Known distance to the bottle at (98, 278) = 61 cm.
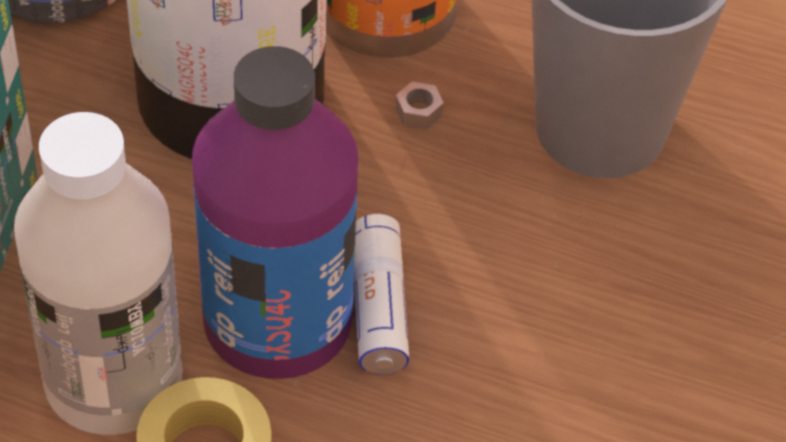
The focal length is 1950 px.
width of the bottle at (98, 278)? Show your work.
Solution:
Distance ≈ 61.0 cm (as stated)
Edge pixels: (23, 280), (174, 265)
Span in pixels = √((174 − 23)² + (280 − 265)²) = 152 px
True span = distance × span in pixels / focal length = 61.0 × 152 / 1950 = 4.8 cm
